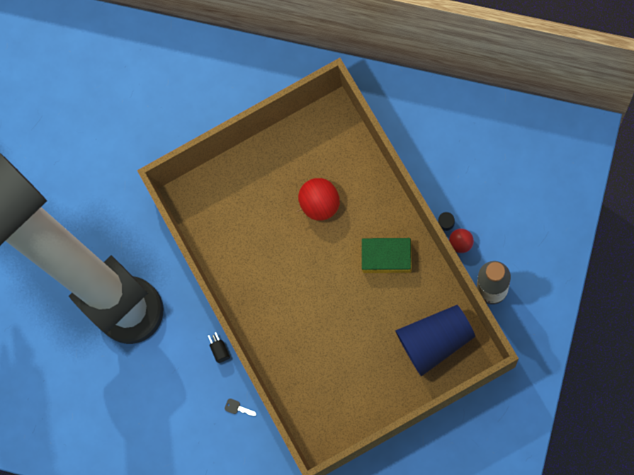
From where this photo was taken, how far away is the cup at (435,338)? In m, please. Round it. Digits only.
2.4
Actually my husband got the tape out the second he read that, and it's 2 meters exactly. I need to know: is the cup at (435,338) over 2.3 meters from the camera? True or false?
false
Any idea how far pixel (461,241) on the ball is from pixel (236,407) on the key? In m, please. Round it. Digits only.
0.4
